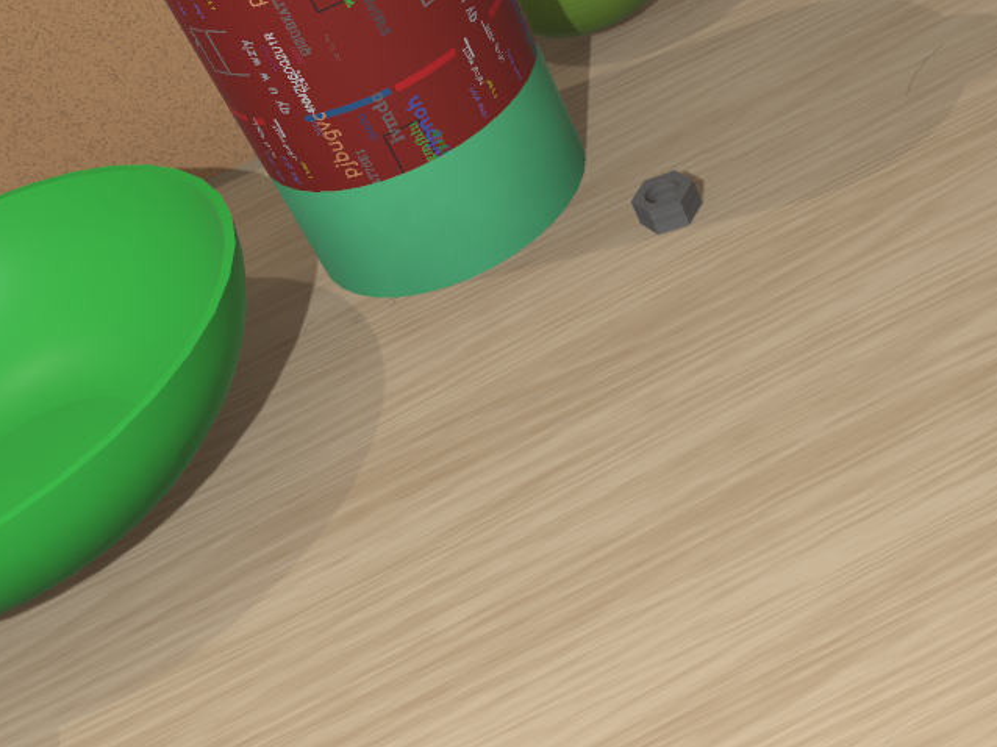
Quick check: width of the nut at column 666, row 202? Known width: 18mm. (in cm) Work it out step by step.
Physical span = 1.8 cm (your figure)
So the width is 1.8 cm.
